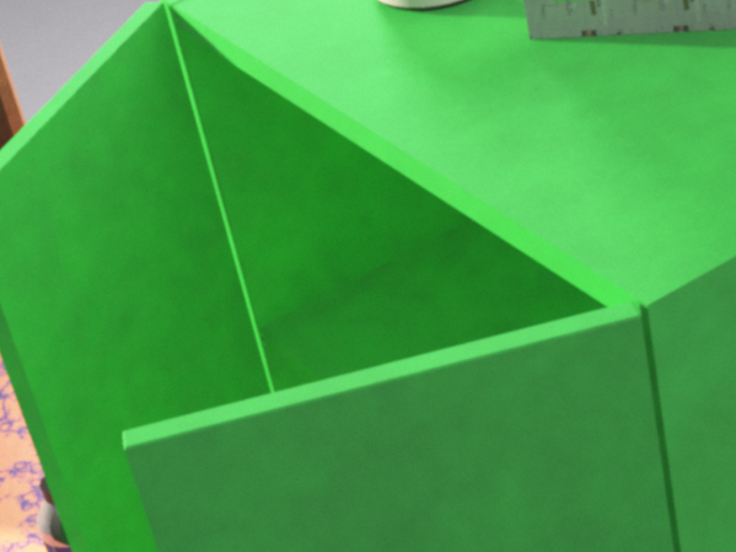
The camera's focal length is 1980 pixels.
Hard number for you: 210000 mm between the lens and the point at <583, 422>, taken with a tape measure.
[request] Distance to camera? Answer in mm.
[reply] 210000 mm can't be right. It looks like about 935 mm.
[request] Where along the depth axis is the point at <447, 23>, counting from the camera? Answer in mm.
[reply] 1190 mm.
